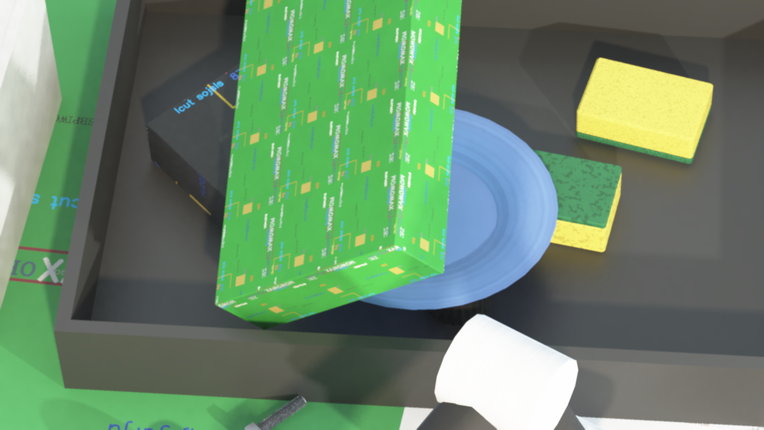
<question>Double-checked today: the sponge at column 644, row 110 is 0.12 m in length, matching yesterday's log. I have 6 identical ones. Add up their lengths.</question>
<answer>0.72 m</answer>
